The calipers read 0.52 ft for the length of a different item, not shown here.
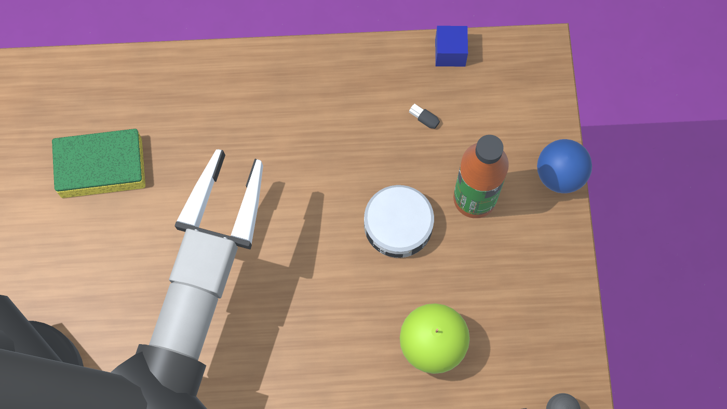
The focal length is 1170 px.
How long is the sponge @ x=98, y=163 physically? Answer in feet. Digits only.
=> 0.4
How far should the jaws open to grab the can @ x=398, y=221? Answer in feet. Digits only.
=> 0.3
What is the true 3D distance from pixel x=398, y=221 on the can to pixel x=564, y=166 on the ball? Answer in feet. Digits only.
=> 0.7
